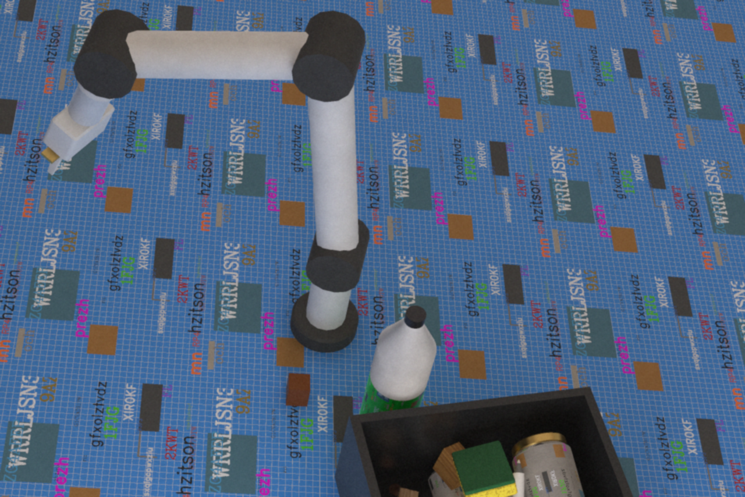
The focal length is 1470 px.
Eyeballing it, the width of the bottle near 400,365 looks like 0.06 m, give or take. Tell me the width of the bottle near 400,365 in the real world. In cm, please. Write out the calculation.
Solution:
Depth ≈ 214.9 cm
Opposite edges: (373, 356), (430, 370)
Apparent size = √((430 - 373)² + (370 - 356)²) = 59 px
True size = depth × apparent size / focal length = 214.9 × 59 / 1470 = 8.6 cm
